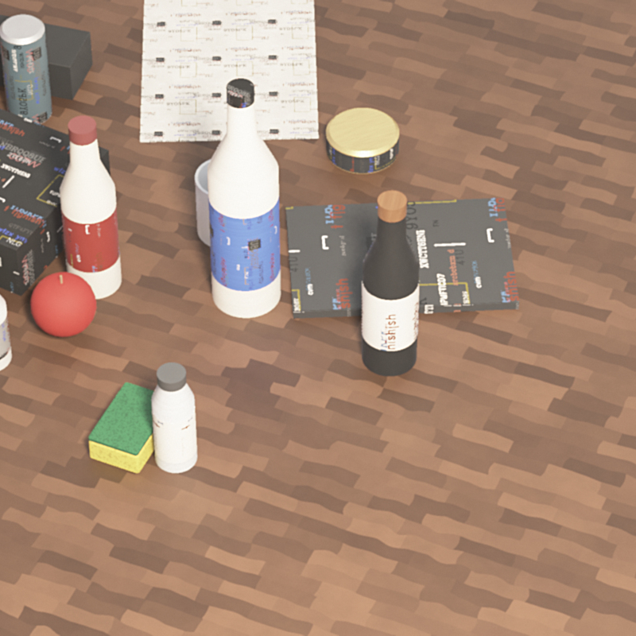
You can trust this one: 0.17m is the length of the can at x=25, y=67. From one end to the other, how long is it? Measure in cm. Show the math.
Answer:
True span ≈ 17.0 cm, as given
There's nothing to calculate: the length is 17.0 cm.
